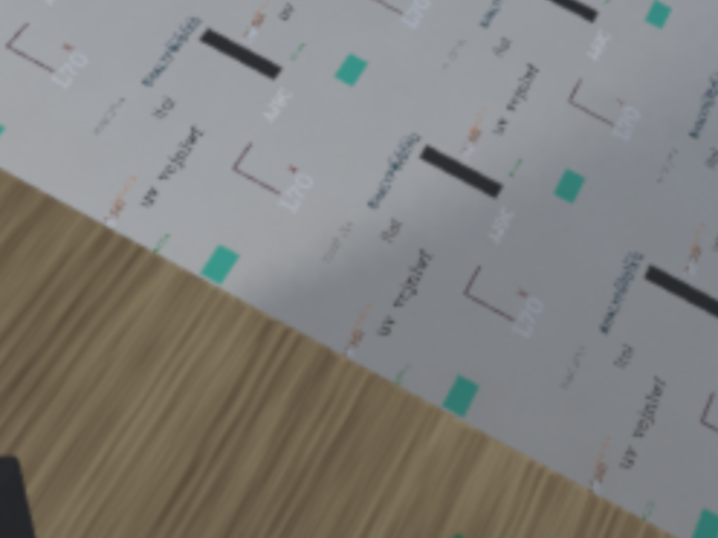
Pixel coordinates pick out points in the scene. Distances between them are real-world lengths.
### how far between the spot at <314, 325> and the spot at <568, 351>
roughly 23.8 centimeters

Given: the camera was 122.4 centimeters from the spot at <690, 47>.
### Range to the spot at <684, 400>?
The depth is 105.5 centimeters.

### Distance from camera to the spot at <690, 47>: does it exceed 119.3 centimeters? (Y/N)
Y

